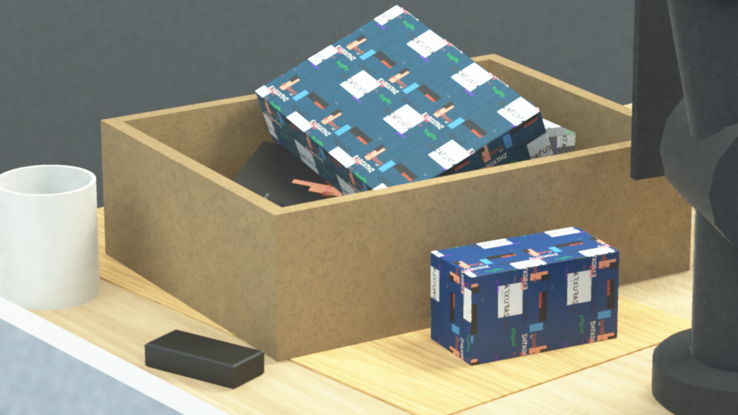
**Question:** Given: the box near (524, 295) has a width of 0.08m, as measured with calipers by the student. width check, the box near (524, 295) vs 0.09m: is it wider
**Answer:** no

